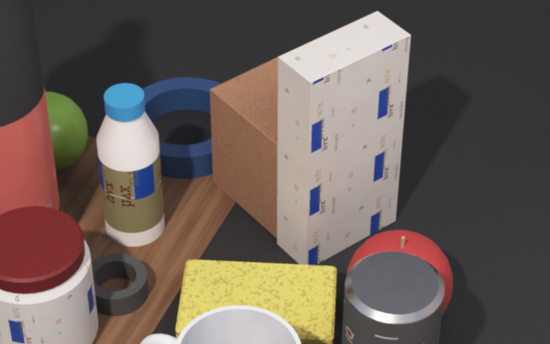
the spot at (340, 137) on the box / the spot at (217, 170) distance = 16cm
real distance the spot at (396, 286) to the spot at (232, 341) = 12.1cm
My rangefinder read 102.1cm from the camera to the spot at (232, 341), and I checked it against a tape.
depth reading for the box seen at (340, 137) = 110.1cm
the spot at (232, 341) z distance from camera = 102.1cm
